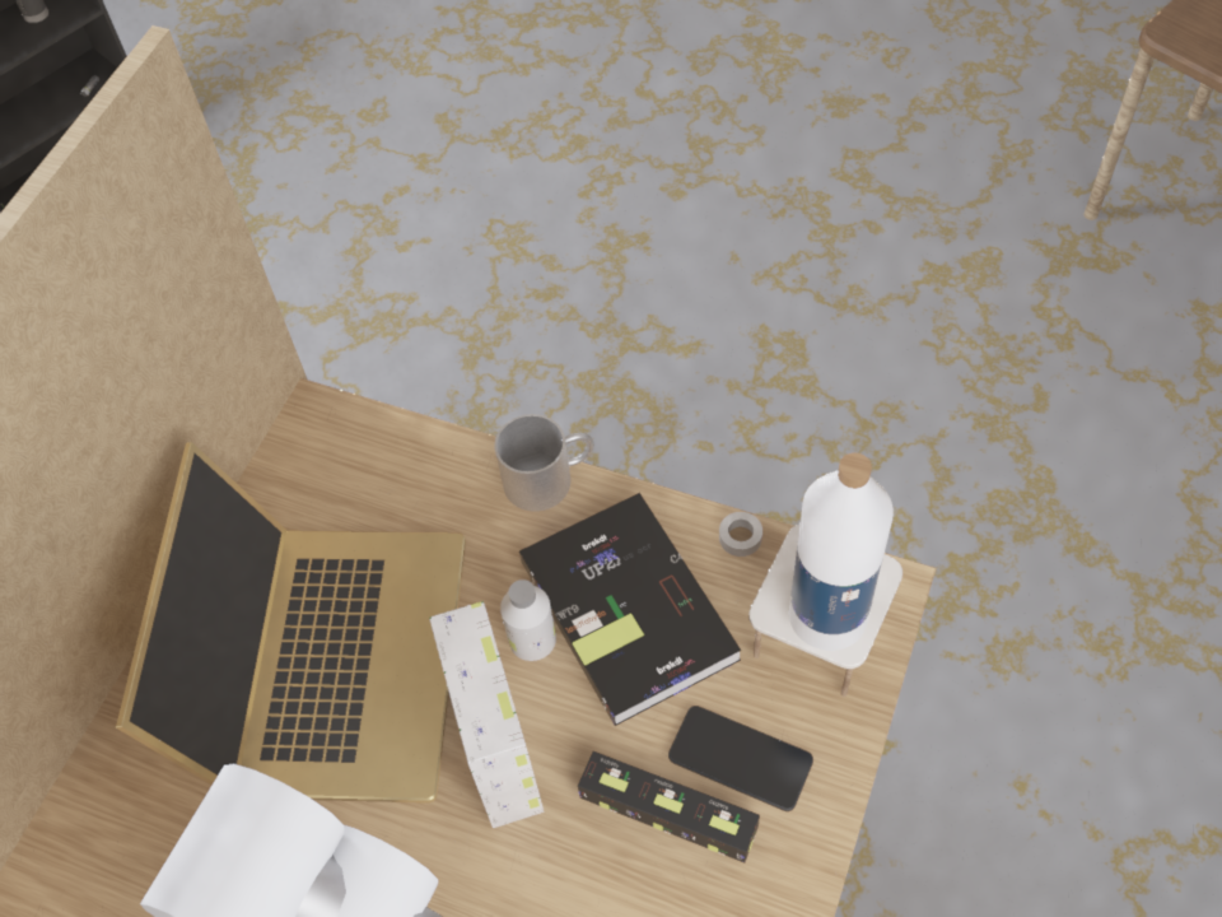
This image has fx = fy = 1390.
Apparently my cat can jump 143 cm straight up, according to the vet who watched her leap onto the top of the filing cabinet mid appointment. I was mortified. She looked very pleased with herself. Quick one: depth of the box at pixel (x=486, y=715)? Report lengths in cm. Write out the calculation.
True size: about 5.7 cm
Opposite edges: (458, 723), (513, 707)
Apparent size = sqrt((513 - 458)^2 + (723 - 707)^2) = 57 px
Depth = focal length * true size / apparent size = 1390 * 5.7 / 57 = 139.0 cm
